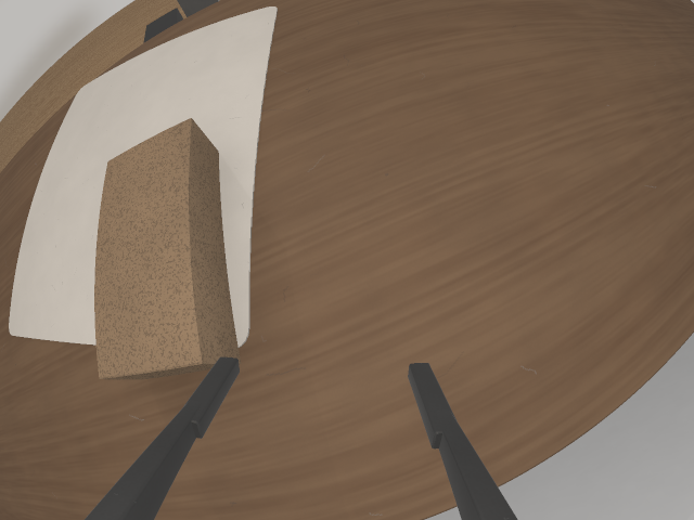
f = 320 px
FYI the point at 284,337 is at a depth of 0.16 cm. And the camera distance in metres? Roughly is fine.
Roughly 0.16 m. The 0.16 cm figure must have the wrong number or unit.
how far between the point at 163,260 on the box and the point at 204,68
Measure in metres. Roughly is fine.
about 0.2 m
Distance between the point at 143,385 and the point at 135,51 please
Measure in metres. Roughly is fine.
about 0.39 m
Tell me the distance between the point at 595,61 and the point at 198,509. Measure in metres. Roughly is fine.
about 0.45 m
